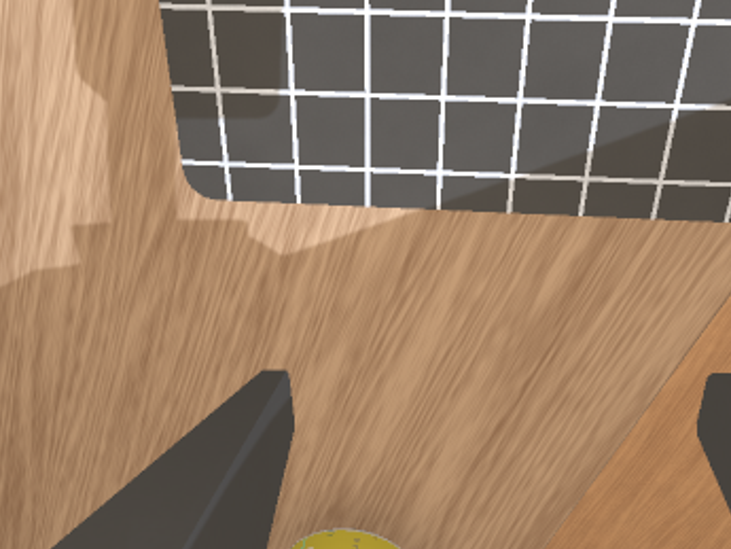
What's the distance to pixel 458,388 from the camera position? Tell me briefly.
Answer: Roughly 10.8in from the viewpoint.
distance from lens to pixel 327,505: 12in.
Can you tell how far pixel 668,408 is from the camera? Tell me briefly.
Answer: 45.2in from the camera.
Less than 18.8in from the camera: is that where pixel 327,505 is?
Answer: Yes.
